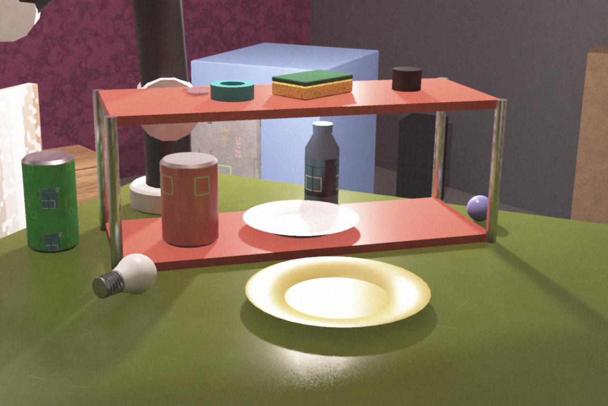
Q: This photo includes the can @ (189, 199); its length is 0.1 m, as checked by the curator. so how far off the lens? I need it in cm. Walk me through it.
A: Actual span ≈ 10.0 cm (as stated)
Opposite edges: (188, 152), (190, 247)
Apparent span = sqrt((190 - 188)^2 + (247 - 152)^2) = 95 px
Focal length ≈ 920 px
Distance from the camera = focal length * actual span / apparent span = 920 * 10.0 / 95 = 96.8 cm
